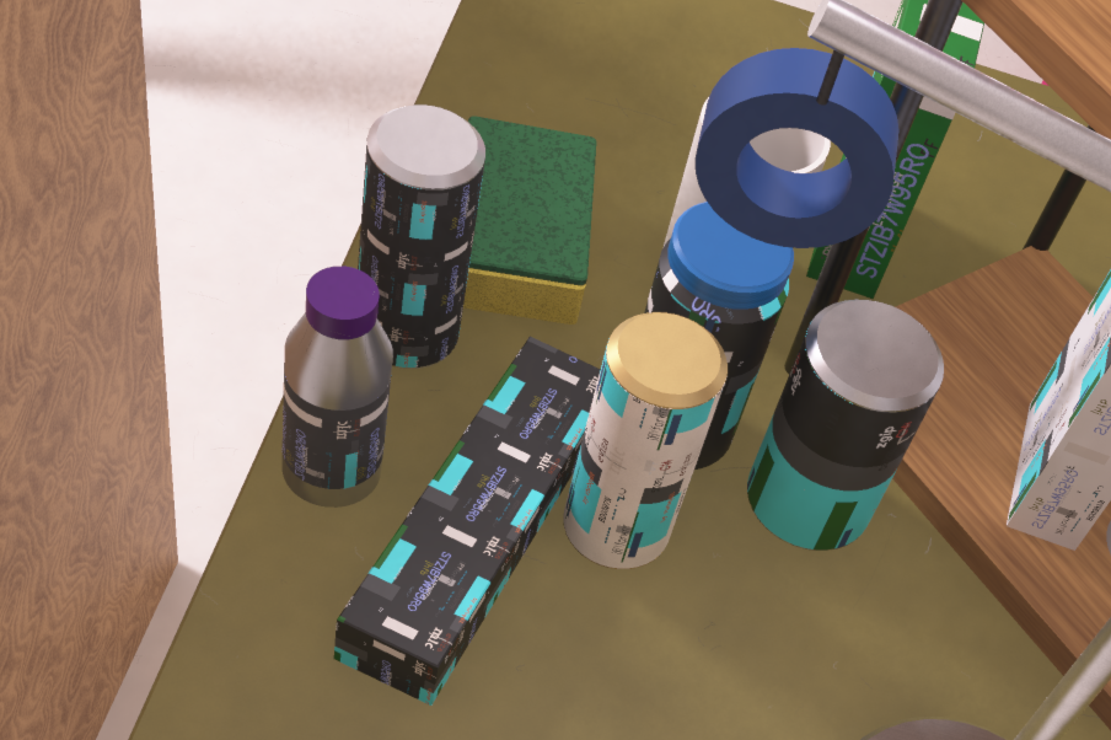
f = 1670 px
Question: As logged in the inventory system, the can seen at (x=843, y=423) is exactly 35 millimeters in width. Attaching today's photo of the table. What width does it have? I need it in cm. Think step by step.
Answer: Physical size ≈ 3.5 cm (given)
Answer: 3.5 cm
